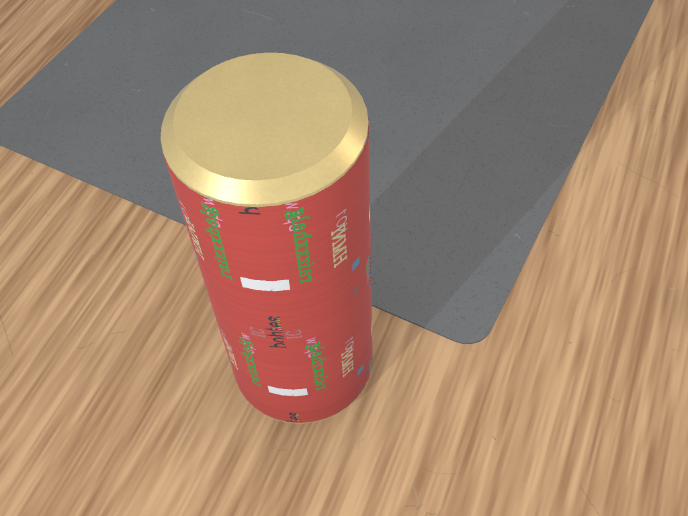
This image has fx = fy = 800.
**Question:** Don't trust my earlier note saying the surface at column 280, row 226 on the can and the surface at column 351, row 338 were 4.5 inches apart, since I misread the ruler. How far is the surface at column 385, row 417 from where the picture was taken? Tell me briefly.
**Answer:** The surface at column 385, row 417 sits about 11.7 inches away.

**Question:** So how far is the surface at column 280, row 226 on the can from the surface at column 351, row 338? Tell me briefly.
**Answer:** roughly 2.9 inches

